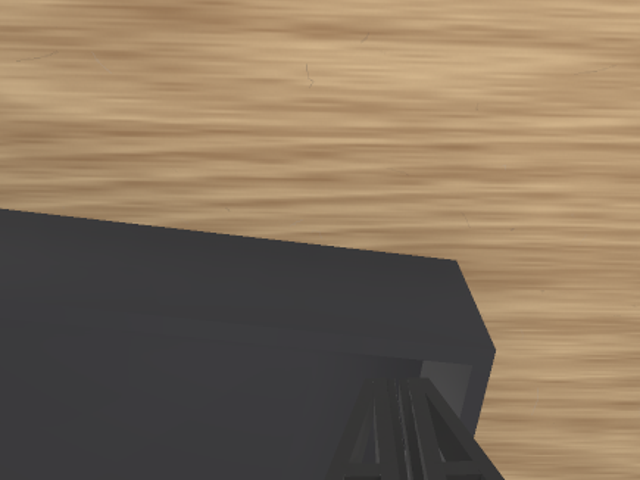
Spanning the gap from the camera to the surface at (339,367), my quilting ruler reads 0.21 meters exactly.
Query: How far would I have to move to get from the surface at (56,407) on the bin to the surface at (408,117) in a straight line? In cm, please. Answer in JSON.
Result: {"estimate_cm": 16.2}
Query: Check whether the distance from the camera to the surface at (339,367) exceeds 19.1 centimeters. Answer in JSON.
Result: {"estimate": true}
